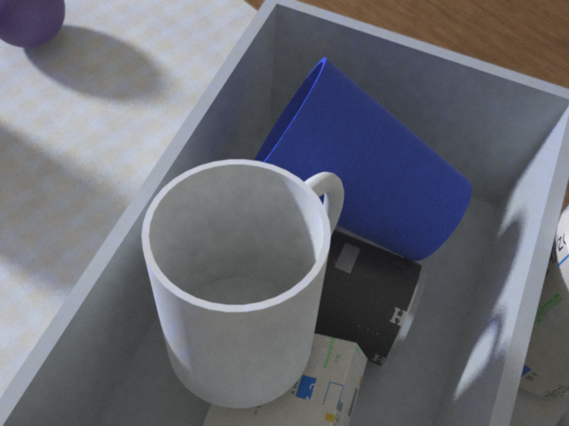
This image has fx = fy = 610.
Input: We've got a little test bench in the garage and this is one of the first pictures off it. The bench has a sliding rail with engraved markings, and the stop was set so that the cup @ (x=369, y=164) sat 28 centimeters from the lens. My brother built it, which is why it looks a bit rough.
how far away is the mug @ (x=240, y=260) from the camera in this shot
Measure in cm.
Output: 28.9 centimeters
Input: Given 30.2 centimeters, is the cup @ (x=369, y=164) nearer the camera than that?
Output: yes
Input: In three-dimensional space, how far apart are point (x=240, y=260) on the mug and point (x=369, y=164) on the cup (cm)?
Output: 7.5 centimeters
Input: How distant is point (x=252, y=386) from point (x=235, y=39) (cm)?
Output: 29.2 centimeters
